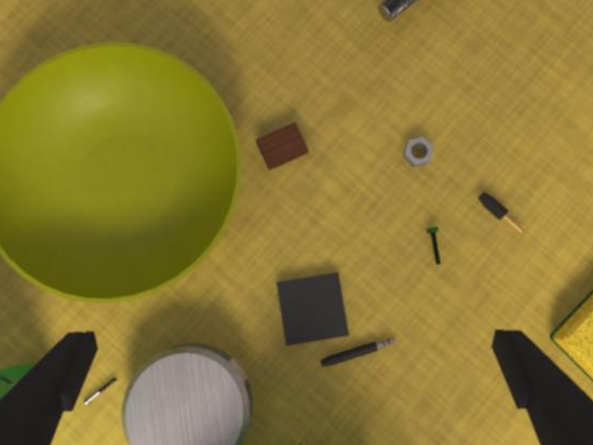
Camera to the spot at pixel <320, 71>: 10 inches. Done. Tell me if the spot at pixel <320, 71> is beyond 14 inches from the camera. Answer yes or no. no
